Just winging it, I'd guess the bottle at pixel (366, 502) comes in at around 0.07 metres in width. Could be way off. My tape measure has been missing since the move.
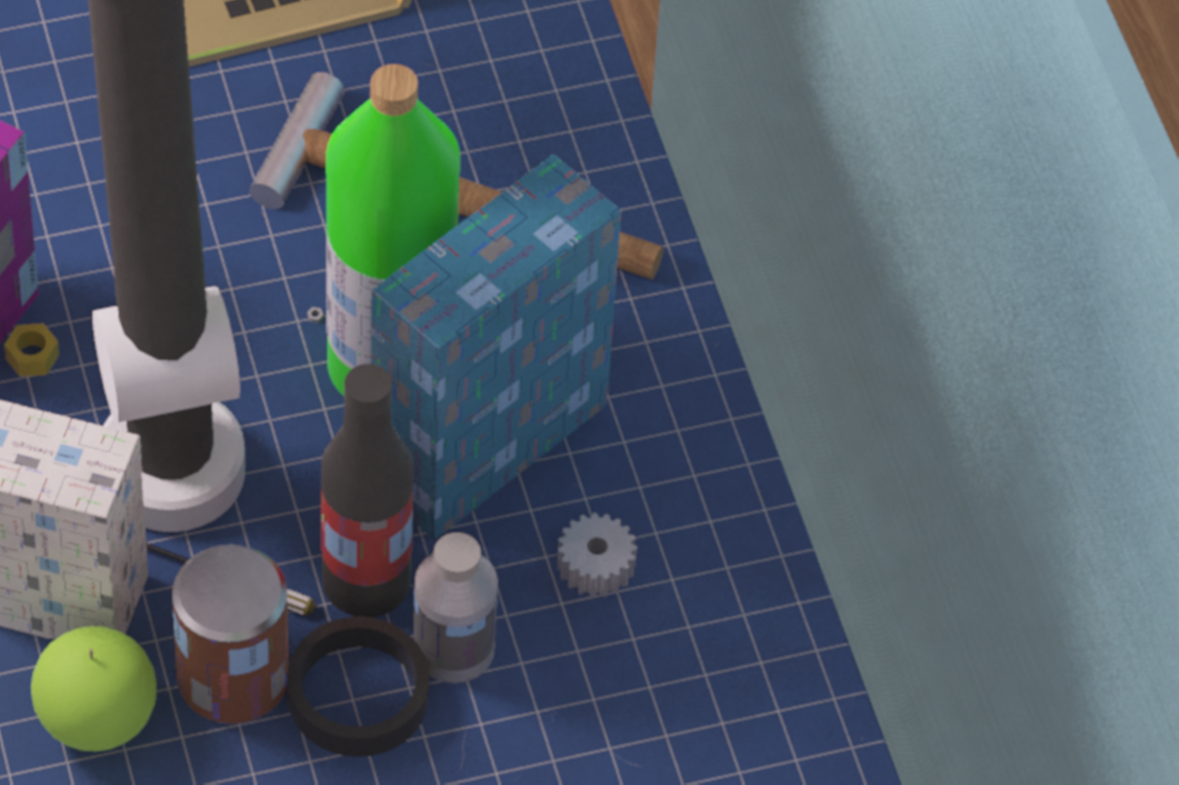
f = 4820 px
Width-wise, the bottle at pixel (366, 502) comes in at 0.06 metres.
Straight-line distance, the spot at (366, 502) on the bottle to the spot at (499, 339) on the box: 0.14 metres.
